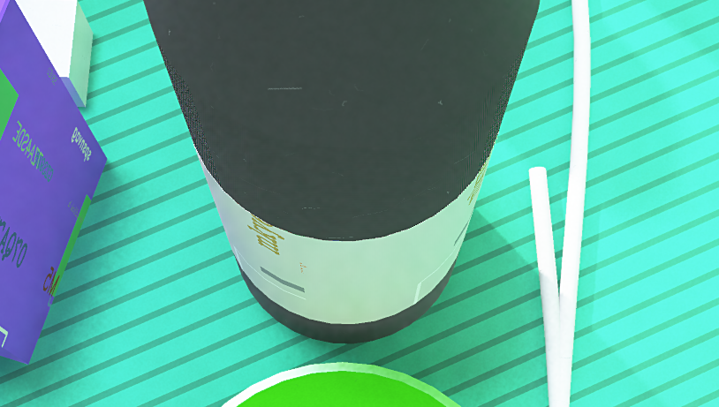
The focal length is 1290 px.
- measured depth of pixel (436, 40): 25.4 cm
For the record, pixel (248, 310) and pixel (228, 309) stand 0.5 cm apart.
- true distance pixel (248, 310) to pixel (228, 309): 0.5 cm
